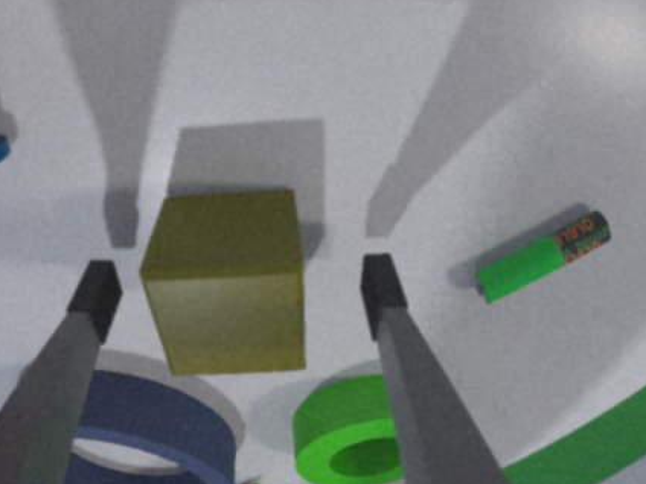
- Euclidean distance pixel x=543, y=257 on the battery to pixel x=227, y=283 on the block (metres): 0.09
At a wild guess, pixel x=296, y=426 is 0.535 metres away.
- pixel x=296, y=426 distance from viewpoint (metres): 0.158
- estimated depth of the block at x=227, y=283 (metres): 0.083
